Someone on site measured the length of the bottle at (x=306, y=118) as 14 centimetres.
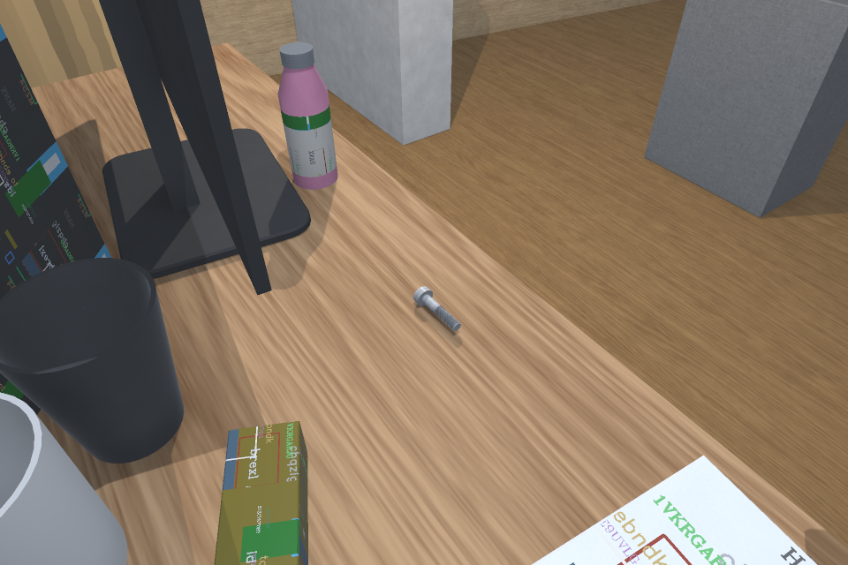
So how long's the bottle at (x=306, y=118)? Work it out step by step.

True size = 14.0 cm (from the question)
No estimate is needed, so the answer is 14.0 cm.
